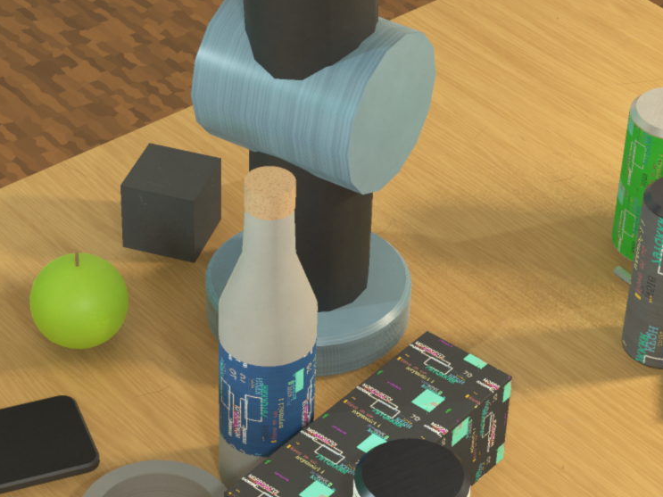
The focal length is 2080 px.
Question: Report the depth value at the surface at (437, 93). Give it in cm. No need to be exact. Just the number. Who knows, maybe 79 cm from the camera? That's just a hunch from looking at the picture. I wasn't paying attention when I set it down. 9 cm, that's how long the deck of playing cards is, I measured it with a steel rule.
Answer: 170

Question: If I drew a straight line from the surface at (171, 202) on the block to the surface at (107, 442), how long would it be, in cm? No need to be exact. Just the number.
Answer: 20

